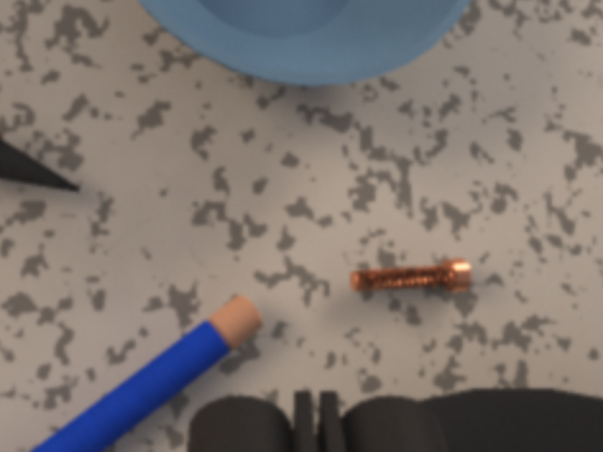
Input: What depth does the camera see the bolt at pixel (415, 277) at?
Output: 221 millimeters.
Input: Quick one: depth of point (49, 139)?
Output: 205 millimeters.
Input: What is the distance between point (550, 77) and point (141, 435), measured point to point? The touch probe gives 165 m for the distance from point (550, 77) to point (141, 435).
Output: That 165 m doesn't fit this picture. I'd estimate 165 millimeters.
